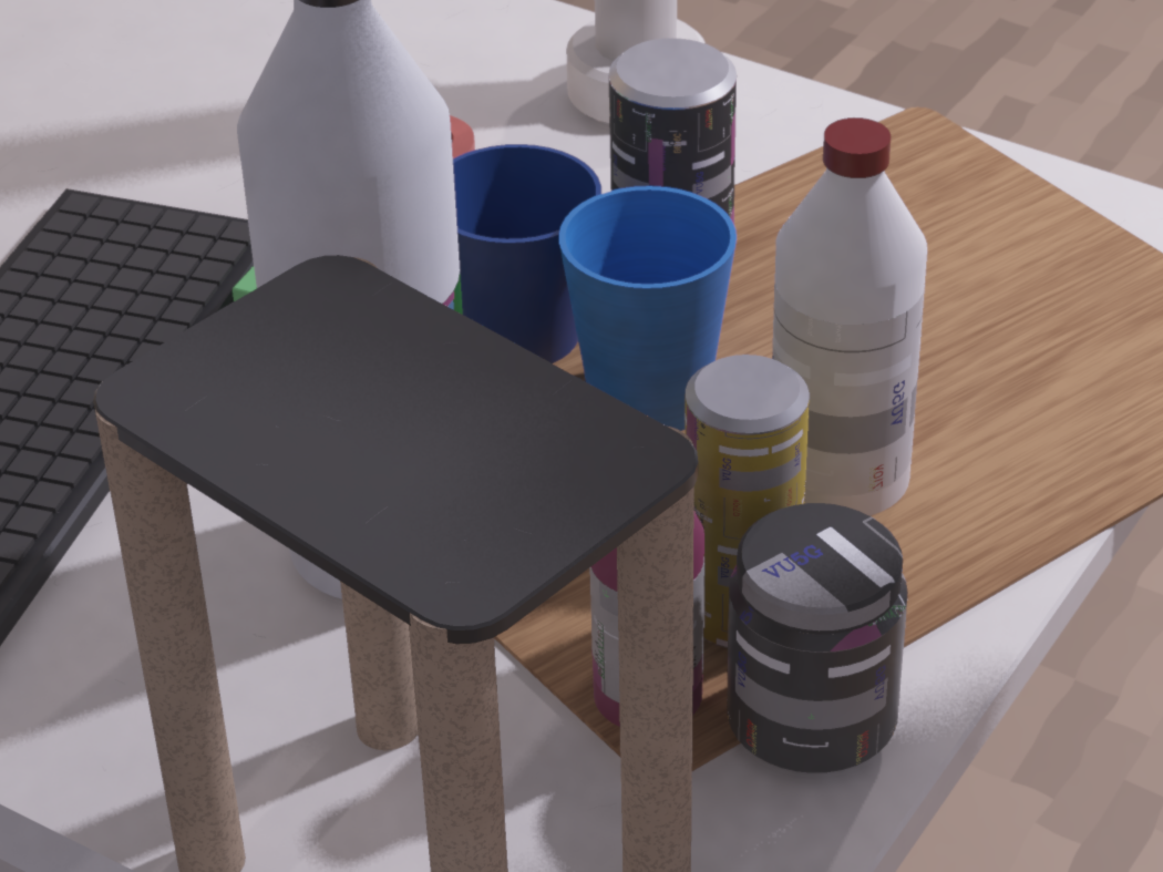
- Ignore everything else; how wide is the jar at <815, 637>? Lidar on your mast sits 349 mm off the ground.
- Looks like 73 mm.
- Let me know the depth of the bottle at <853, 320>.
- About 1159 mm from the camera.
